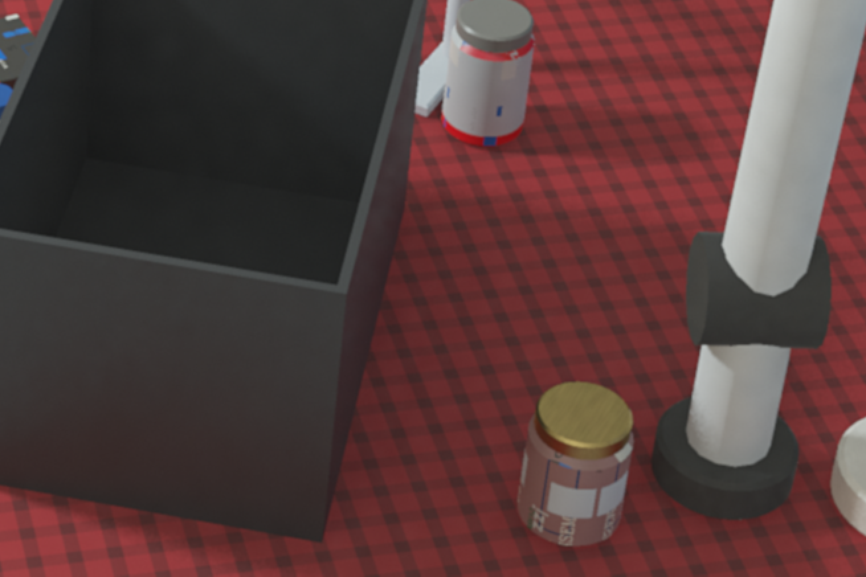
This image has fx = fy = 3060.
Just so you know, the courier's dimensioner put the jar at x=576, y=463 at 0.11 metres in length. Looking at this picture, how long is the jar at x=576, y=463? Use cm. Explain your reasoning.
Actual size: about 11.0 cm (from the question)
Answer: 11.0 cm
